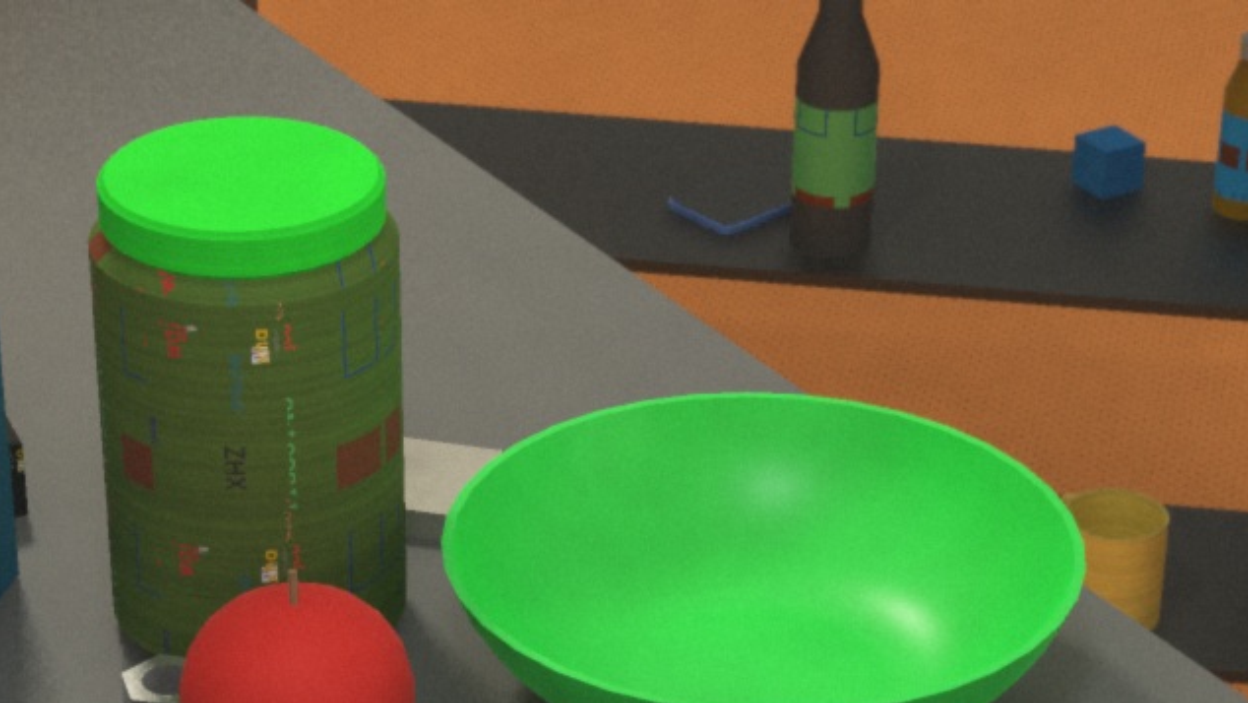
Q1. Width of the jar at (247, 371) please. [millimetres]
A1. Approximately 87mm.

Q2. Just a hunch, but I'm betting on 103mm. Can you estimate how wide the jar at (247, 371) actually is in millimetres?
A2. Approximately 87mm.

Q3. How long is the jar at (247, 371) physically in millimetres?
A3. Approximately 135mm.

